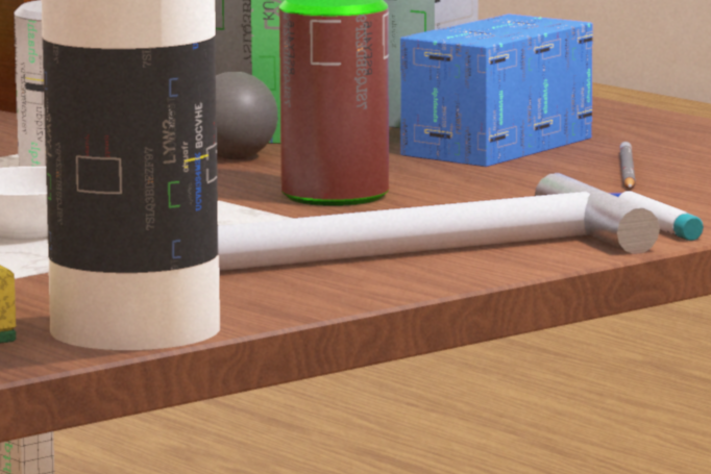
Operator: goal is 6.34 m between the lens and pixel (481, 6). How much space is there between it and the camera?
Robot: Around 6.5 m
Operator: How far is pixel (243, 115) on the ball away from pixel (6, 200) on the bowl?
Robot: Around 0.27 m
